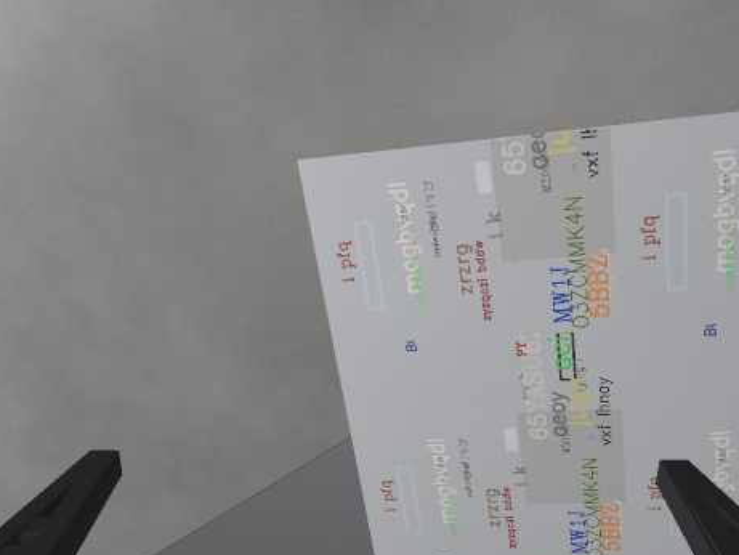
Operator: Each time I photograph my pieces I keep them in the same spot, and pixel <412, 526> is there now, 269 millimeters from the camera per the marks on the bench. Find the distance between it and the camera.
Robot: It's 269 millimeters away.
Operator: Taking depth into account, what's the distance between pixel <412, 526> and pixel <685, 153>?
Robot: Straight line: 168 millimeters.
